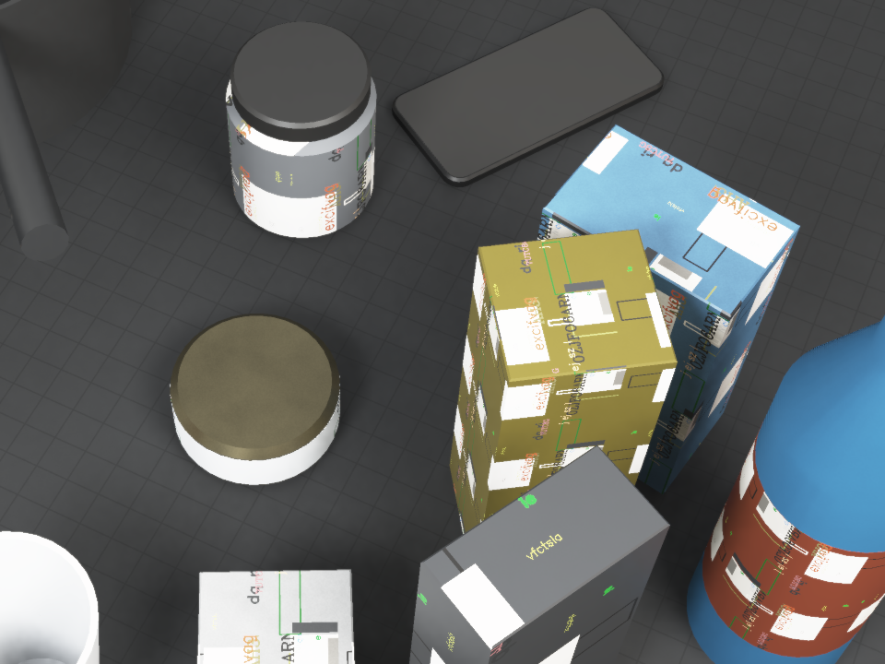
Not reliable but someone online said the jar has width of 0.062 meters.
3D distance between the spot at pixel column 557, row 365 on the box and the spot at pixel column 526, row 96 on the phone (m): 0.346
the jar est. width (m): 0.076
